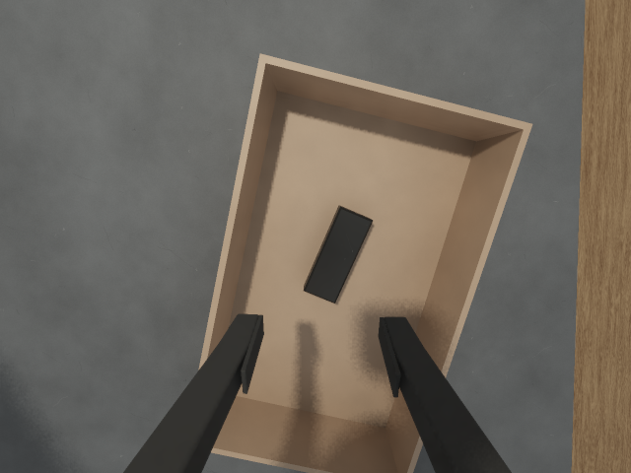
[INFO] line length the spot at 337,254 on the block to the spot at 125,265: 17 centimeters
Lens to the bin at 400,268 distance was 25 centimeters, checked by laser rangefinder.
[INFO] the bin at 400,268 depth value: 25 centimeters
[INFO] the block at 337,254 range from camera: 23.1 centimeters
